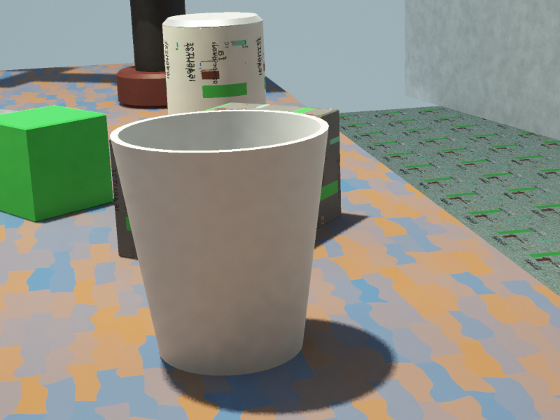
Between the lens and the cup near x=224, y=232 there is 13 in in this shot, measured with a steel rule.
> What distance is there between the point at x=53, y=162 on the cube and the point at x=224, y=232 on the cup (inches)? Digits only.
9.8
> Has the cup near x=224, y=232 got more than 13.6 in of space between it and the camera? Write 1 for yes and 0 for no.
0
